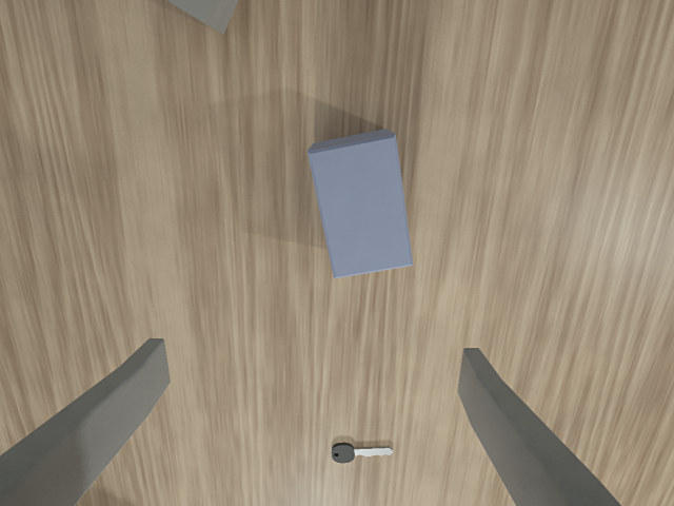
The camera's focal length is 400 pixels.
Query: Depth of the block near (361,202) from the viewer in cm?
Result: Roughly 20.4 centimeters.
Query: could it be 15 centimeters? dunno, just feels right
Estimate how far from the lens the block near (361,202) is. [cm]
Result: Roughly 20.4 centimeters.
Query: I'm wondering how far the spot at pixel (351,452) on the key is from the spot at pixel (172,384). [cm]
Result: Roughly 14.7 centimeters.
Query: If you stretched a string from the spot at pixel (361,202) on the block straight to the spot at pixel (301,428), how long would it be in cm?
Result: Roughly 19.9 centimeters.
